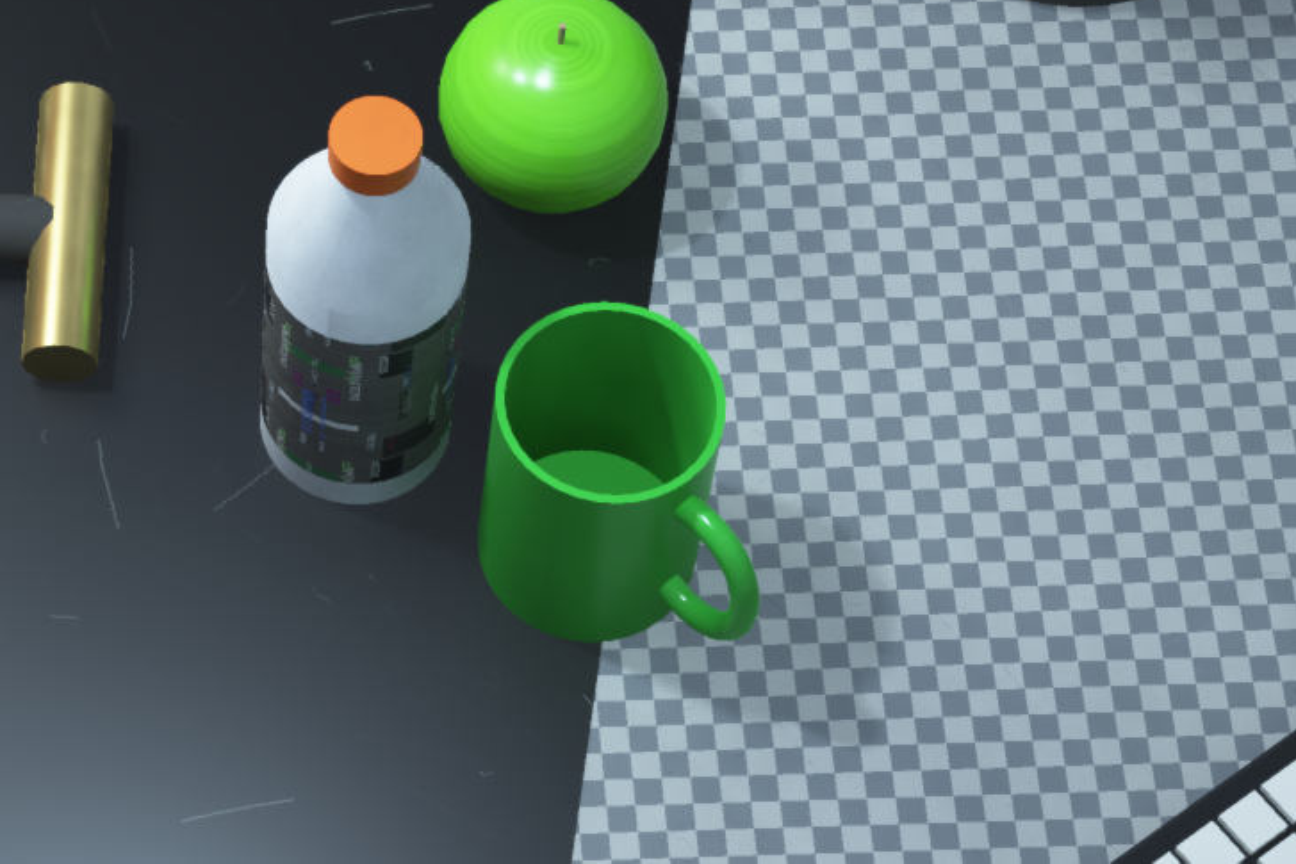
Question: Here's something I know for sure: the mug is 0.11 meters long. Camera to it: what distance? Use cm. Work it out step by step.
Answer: Actual size = 11.0 cm, as given
Edge pixels: (615, 303), (619, 638)
Size in pixels = √((619 − 615)² + (638 − 303)²) = 335 px
Focal length ≈ 4730 px
Depth = focal length × actual size / size in pixels = 4730 × 11.0 / 335 = 155.3 cm
